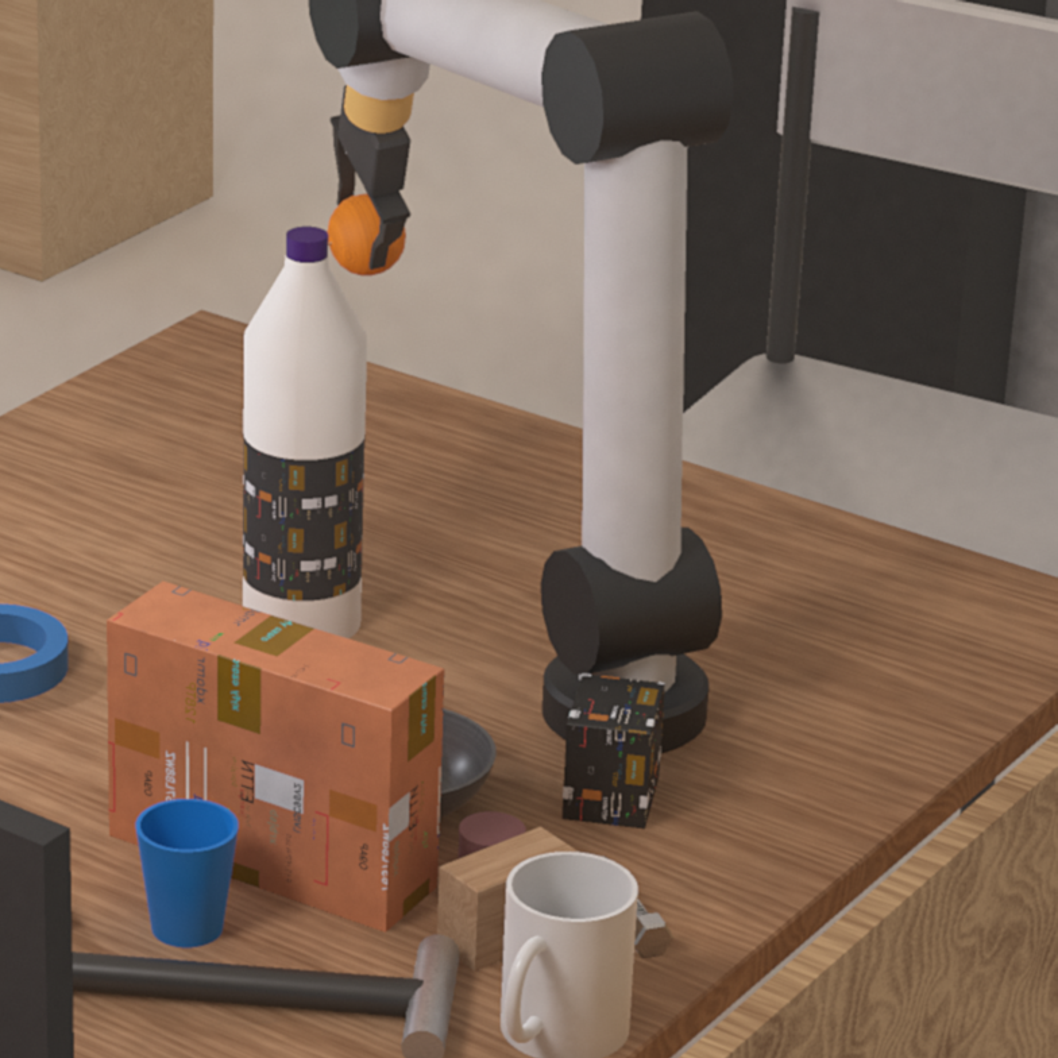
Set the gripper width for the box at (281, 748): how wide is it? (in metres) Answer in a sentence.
The physical width of the box at (281, 748) comes out to 0.23 meters.
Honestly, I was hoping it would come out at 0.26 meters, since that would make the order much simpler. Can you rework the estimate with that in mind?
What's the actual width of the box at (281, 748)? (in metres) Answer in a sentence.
The span of the box at (281, 748) from edge to edge is 0.23 meters.
